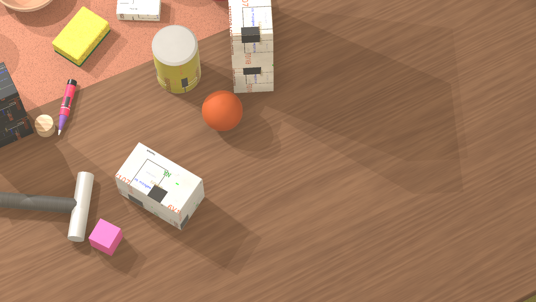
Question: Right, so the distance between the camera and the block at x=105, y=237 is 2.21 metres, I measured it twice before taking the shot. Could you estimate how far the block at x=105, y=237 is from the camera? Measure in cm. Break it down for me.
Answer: Distance ≈ 221.0 cm, as given
Answer: 221.0 cm
